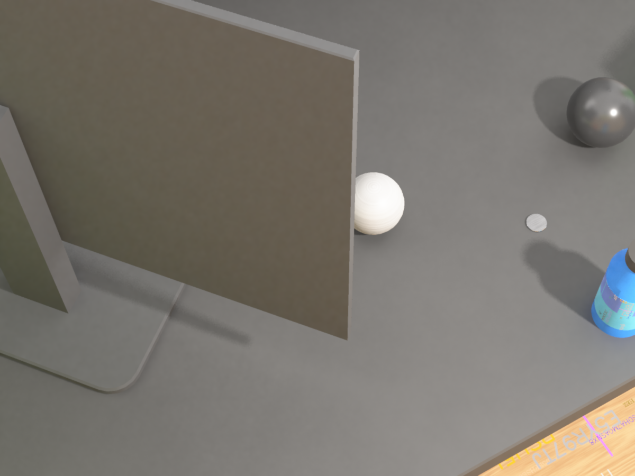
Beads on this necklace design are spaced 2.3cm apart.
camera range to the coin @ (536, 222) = 107.6cm.
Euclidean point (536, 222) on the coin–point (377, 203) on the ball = 15.8cm.
